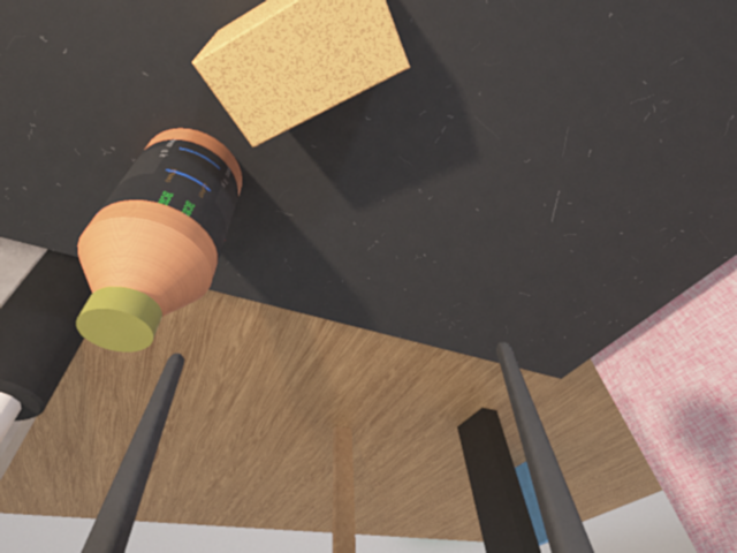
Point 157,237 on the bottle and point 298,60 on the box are 103 mm apart.
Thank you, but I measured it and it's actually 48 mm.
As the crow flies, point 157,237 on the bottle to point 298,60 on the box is 48 mm.
